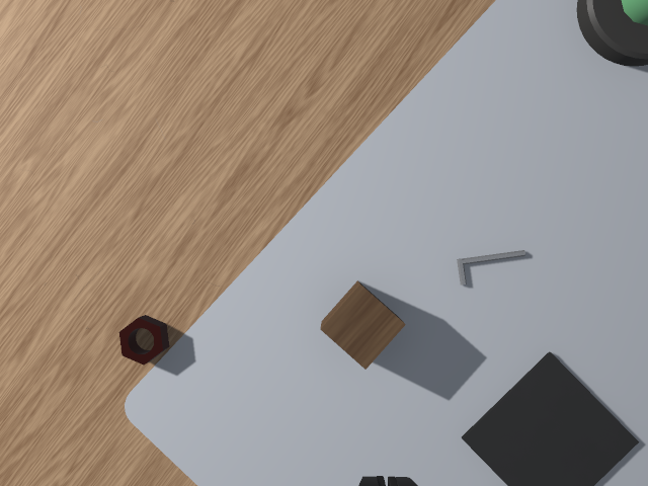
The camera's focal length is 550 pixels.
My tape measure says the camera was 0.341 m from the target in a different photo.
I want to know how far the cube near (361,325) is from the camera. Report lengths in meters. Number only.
0.391
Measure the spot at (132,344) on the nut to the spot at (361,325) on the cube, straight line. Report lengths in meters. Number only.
0.182
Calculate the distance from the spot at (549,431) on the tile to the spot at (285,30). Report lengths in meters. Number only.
0.379
